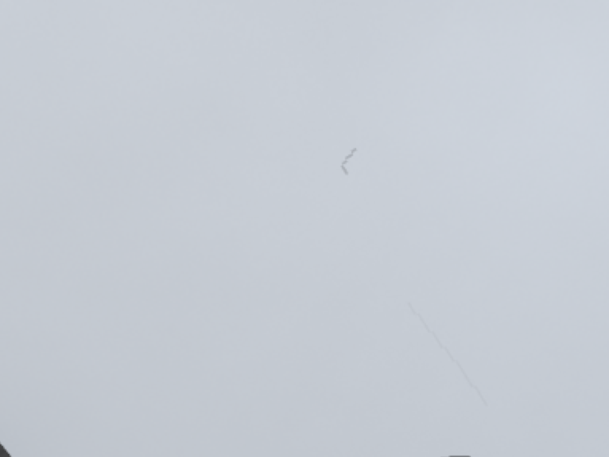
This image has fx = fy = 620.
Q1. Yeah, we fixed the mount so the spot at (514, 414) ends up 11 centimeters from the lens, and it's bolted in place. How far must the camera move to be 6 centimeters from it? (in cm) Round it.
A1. 5 centimeters.

